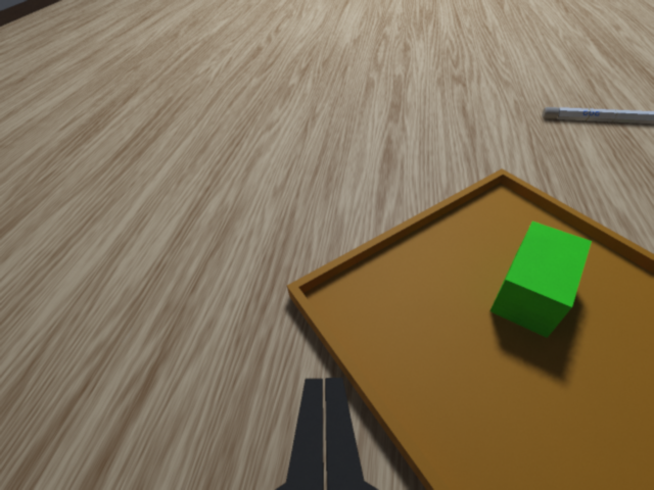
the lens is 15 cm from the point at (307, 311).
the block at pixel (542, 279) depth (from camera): 13 cm
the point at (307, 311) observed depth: 15 cm
